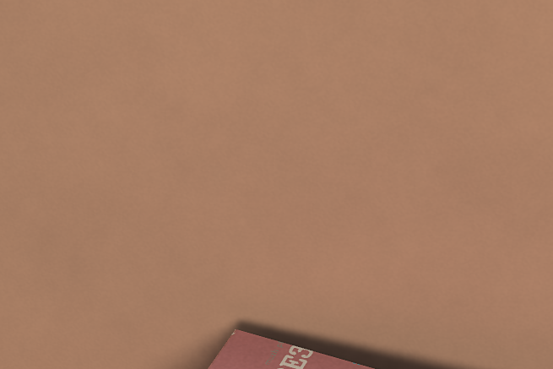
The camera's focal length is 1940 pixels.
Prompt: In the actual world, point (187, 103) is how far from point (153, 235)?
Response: about 3.5cm

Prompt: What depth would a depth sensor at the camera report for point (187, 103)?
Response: about 39.3cm

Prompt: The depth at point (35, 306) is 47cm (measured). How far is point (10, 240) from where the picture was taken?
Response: about 46cm

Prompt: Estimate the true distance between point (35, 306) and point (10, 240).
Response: about 2cm

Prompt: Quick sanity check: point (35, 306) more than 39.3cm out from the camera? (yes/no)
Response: yes

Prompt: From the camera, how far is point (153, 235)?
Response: about 44.9cm

